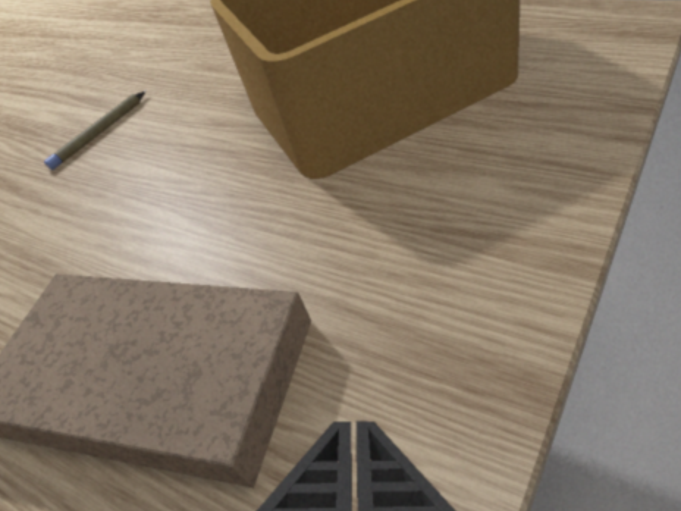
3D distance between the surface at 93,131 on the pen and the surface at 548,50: 31.8 centimetres.
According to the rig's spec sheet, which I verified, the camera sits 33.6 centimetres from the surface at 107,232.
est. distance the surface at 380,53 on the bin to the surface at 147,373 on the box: 19.3 centimetres.
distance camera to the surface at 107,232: 33.6 centimetres.
